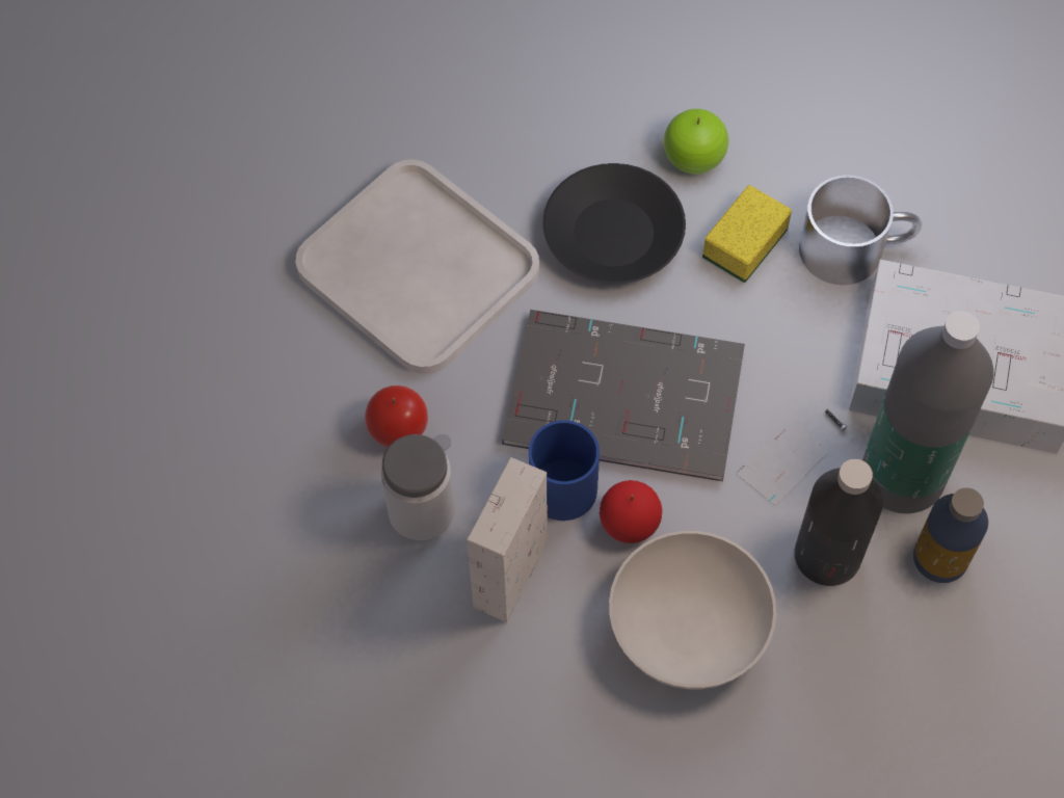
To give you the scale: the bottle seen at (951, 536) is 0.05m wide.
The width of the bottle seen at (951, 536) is 0.05m.
